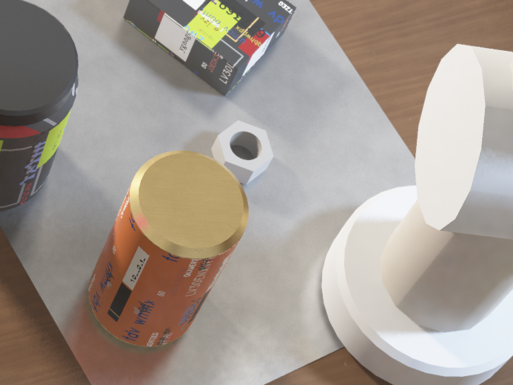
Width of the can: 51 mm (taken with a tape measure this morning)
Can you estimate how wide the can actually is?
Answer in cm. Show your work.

True size ≈ 5.1 cm (from the question)
Answer: 5.1 cm
